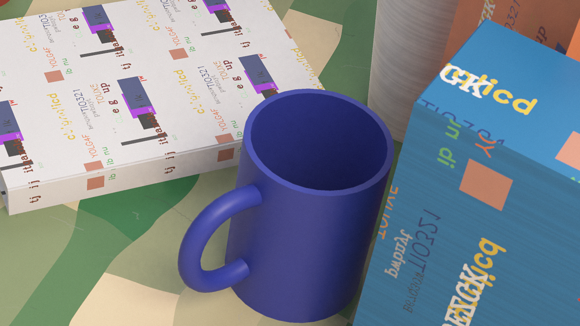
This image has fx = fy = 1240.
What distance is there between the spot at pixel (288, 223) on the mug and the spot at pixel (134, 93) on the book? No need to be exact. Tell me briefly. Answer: About 15 cm, straight-line.
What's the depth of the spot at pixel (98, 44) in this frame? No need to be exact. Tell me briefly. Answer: About 66 cm from the camera.
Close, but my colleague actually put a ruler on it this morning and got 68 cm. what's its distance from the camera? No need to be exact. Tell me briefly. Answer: I'll go with the given 68 cm.
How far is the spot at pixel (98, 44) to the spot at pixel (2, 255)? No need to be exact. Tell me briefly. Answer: It comes to 14 cm.
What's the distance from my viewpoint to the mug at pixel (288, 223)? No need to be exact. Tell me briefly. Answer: The depth is 54 cm.
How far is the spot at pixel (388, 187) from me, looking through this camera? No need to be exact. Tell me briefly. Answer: 66 cm.
